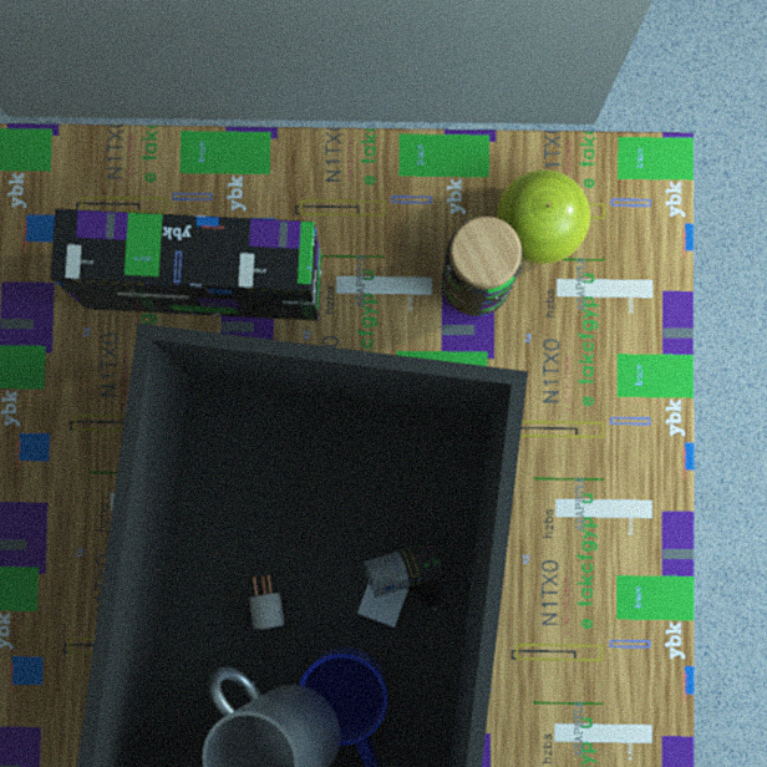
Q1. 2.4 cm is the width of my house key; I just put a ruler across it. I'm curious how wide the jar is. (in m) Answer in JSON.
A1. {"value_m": 0.06}

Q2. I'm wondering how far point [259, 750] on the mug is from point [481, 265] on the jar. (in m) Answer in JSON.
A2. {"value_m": 0.44}

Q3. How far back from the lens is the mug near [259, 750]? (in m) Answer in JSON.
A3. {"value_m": 1.22}

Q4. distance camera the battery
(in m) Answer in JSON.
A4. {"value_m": 1.26}

